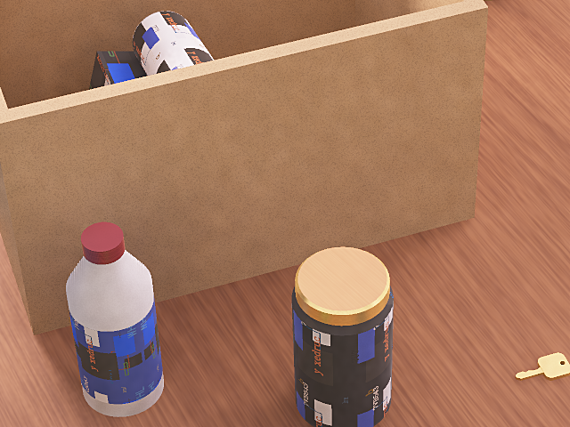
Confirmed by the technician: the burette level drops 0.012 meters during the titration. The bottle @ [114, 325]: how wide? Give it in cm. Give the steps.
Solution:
Distance from the camera ≈ 124.8 cm
Edges: (72, 324), (155, 314)
Apparent size = √((155 - 72)² + (324 - 314)²) = 84 px
Focal length ≈ 1710 px
True size = distance from the camera · apparent size / focal length = 124.8 · 84 / 1710 = 6.1 cm
